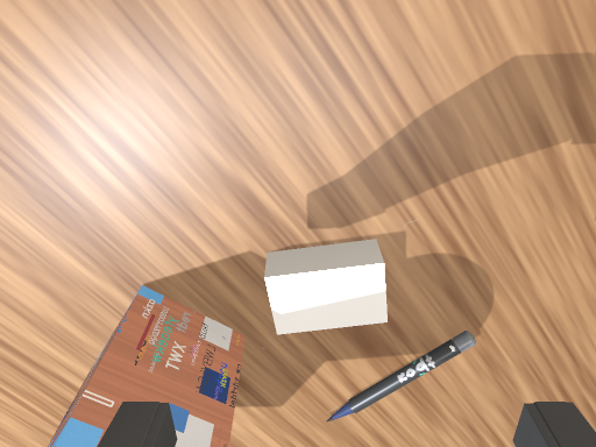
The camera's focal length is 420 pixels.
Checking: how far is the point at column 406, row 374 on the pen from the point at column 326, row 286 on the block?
From the point at column 406, row 374 on the pen to the point at column 326, row 286 on the block it is 0.077 meters.
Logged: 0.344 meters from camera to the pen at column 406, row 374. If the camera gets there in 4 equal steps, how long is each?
That would be 0.086 meters.
